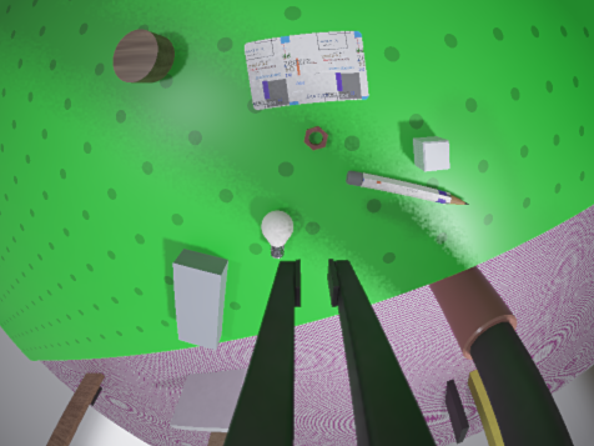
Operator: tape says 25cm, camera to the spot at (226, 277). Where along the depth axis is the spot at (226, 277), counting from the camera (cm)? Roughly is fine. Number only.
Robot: 25
